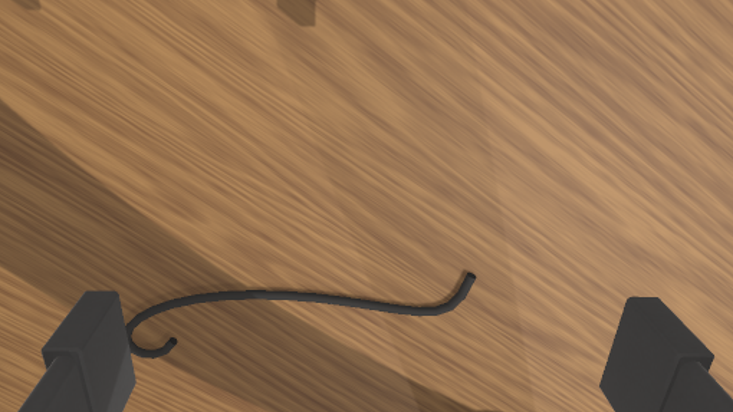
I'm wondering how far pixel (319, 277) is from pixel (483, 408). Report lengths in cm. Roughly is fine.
Close to 15 centimetres.

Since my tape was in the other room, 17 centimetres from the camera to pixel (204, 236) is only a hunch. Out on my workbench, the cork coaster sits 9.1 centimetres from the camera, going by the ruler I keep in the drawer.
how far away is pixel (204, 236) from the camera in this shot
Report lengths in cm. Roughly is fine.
Looks like 29 centimetres.

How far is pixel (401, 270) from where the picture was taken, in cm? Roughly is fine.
Depth: 30 centimetres.

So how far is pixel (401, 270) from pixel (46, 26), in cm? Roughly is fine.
I'd say 23 centimetres.

